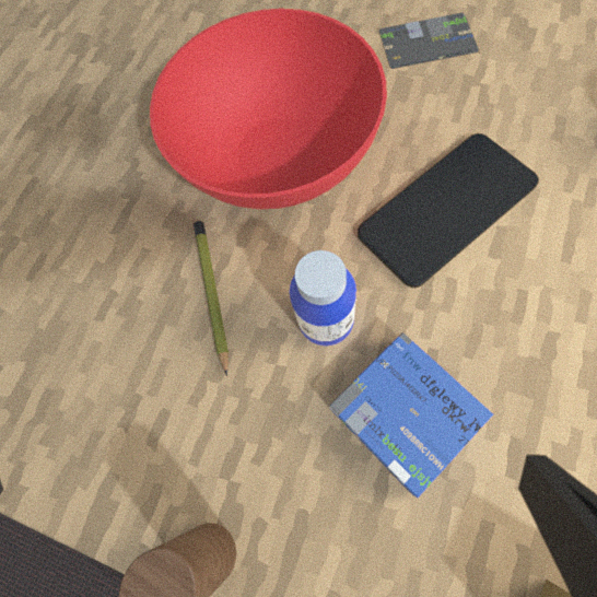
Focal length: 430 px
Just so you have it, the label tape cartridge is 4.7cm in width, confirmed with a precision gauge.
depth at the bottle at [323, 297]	25cm
